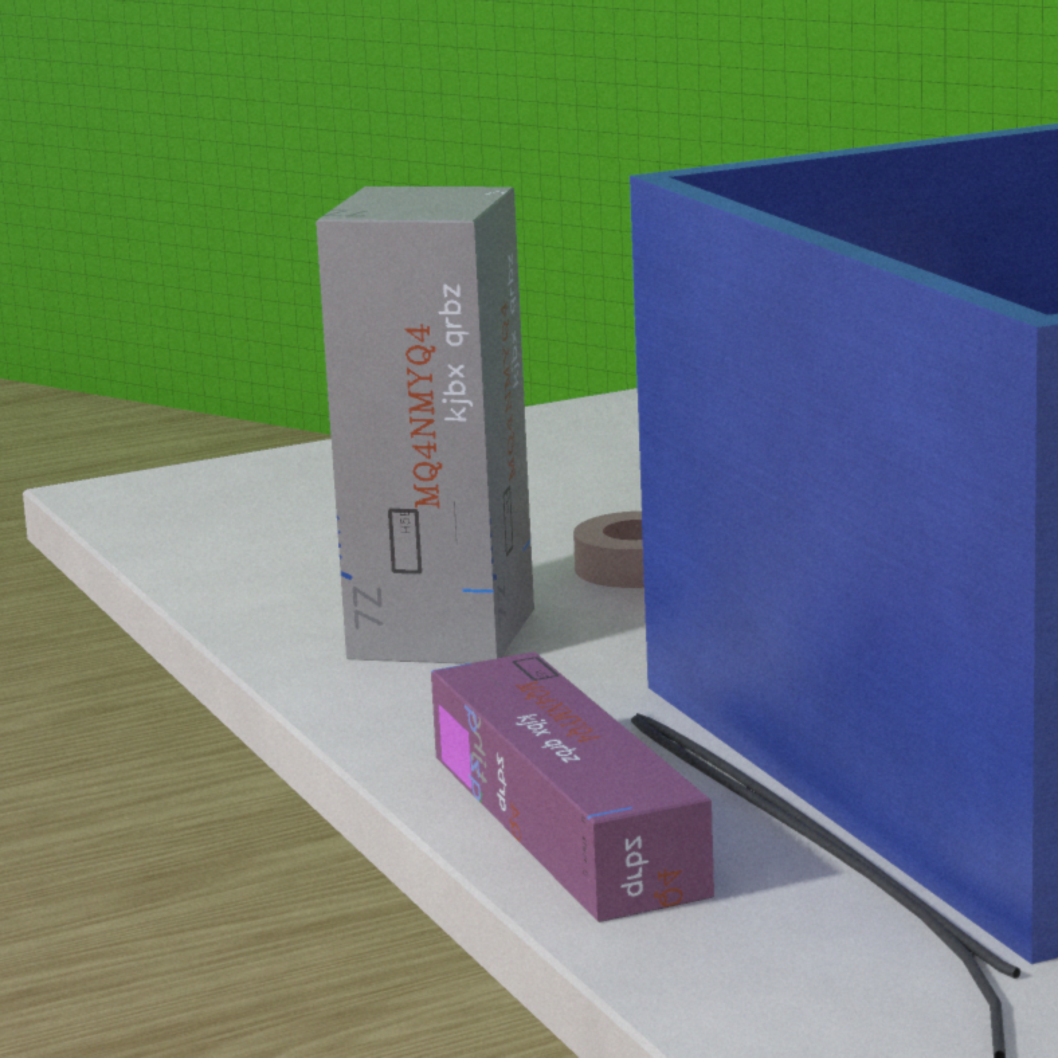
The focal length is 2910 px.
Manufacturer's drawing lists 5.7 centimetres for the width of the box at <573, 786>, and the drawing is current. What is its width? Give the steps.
Real size = 5.7 cm (from the question)
No estimate is needed, so the answer is 5.7 cm.
